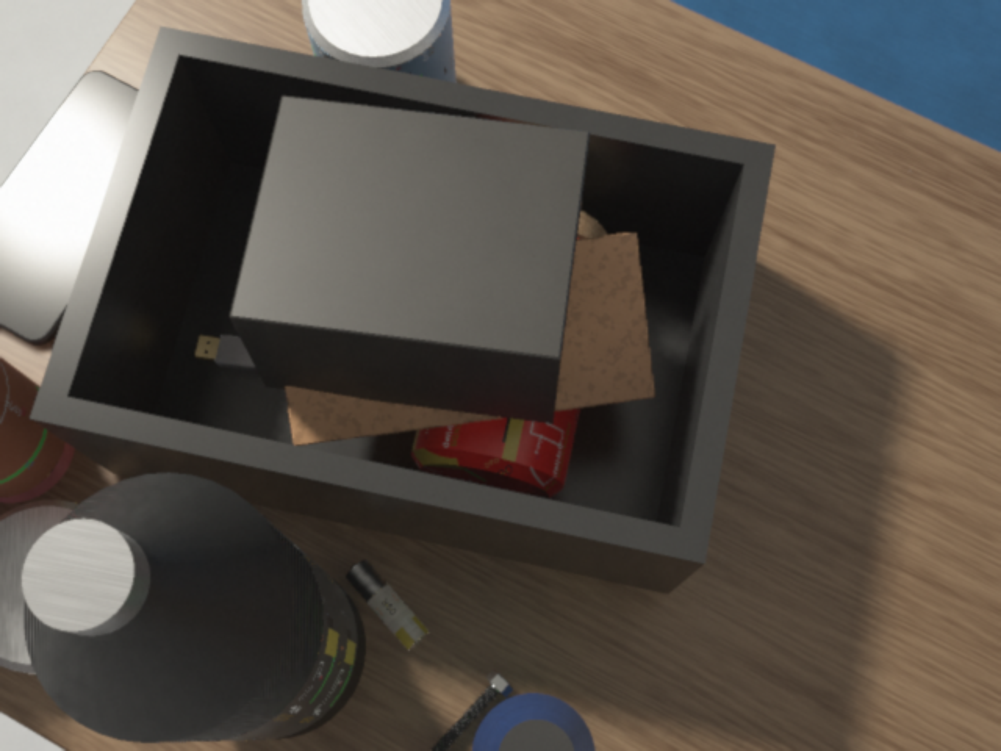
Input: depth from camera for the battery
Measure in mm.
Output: 620
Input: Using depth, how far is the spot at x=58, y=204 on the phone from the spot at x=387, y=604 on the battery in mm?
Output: 293
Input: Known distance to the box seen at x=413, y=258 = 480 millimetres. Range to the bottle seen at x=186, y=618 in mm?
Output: 343
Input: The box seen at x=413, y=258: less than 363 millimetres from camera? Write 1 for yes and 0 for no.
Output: 0
